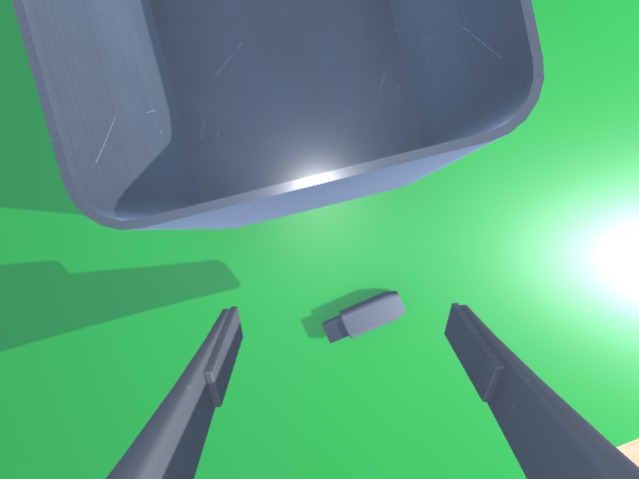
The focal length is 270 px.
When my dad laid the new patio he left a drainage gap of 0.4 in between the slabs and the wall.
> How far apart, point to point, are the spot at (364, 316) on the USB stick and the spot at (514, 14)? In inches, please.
Roughly 5.3 in.
